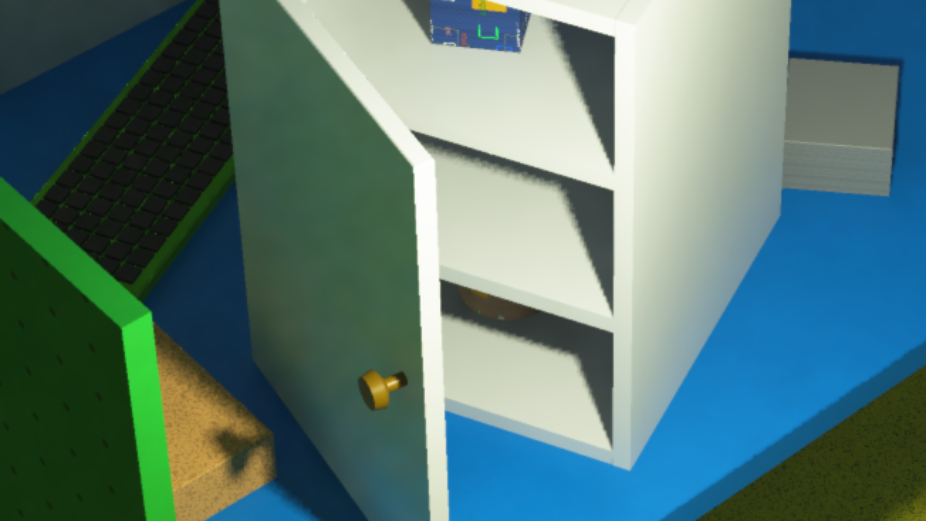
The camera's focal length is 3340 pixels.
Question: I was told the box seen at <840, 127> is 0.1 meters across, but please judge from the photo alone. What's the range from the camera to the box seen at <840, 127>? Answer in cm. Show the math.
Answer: Real span ≈ 8.5 cm
Edges: (786, 123), (894, 131)
Apparent span = √((894 - 786)² + (131 - 123)²) = 108 px
Depth = focal length · real span / apparent span = 3340 · 8.5 / 108 = 262.9 cm
